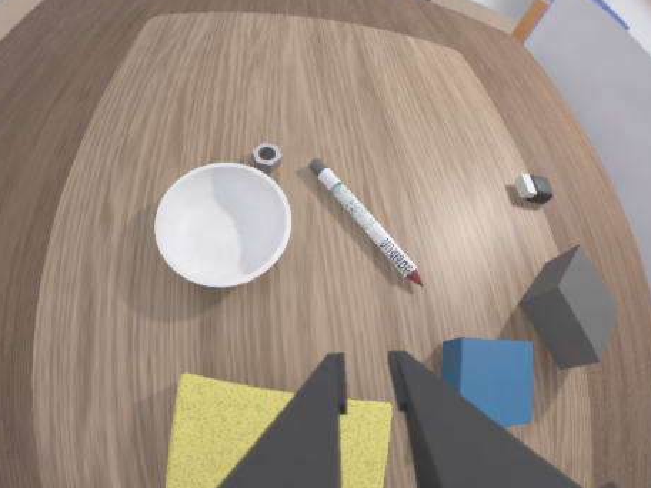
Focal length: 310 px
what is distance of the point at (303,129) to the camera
about 24.8 centimetres
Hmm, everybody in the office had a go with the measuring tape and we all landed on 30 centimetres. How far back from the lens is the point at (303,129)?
30 centimetres
